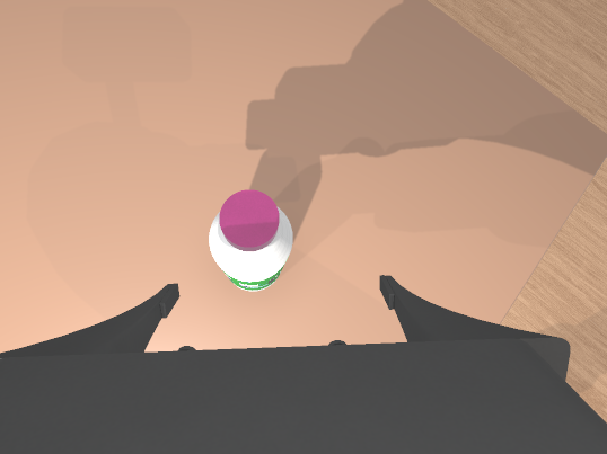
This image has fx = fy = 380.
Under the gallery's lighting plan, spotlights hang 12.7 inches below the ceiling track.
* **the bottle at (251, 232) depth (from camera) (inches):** 7.5
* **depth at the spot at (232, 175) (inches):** 14.4
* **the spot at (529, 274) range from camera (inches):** 14.9
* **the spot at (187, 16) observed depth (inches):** 15.8
